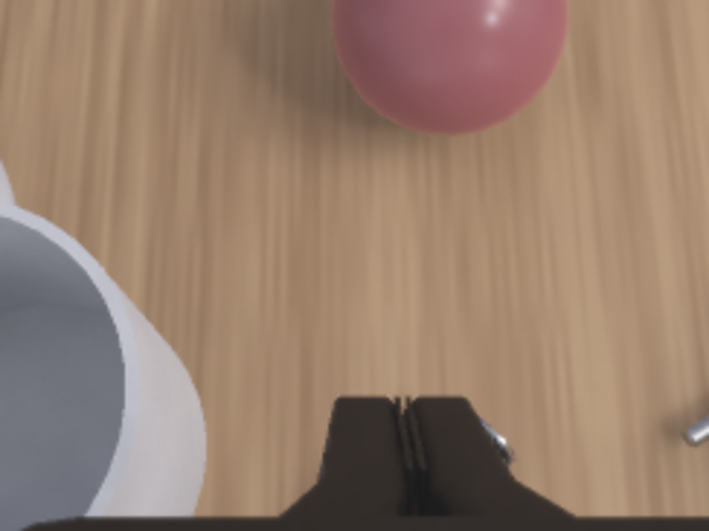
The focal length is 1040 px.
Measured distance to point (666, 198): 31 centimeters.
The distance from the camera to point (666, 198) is 31 centimeters.
